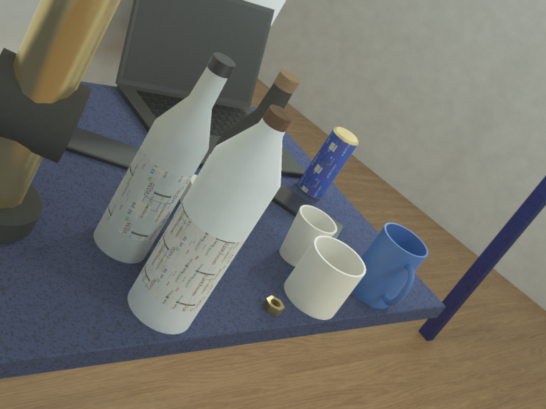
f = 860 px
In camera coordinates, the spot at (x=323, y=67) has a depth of 422.8 centimetres.
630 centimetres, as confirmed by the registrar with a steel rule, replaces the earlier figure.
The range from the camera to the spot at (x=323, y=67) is 630 centimetres.
